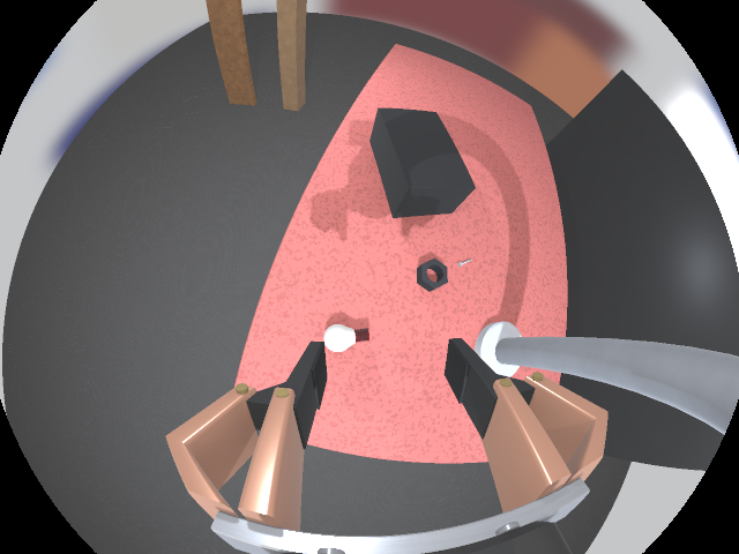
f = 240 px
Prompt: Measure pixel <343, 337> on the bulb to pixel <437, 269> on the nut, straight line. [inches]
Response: 6.4 inches

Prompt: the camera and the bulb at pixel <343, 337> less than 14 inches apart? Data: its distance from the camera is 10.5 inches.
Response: Yep

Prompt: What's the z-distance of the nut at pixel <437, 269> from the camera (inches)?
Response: 13.1 inches

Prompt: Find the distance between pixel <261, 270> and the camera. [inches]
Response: 45.3 inches

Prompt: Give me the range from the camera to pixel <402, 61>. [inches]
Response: 20 inches

